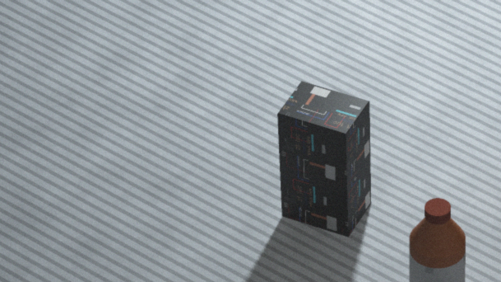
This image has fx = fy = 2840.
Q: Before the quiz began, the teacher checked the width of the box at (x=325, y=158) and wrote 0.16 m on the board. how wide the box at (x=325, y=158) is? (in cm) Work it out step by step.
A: True size = 16.0 cm (as stated)
Answer: 16.0 cm
